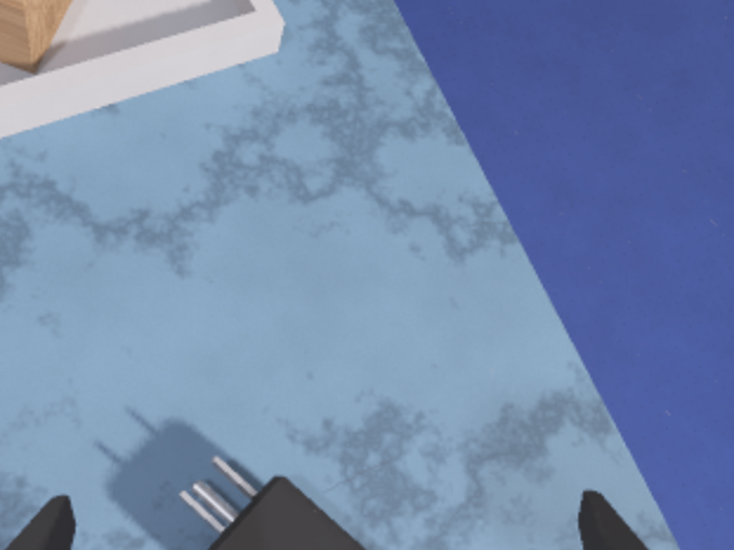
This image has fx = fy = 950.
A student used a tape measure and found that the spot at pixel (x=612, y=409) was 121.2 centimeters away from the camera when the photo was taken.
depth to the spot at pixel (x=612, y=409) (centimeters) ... 121.2
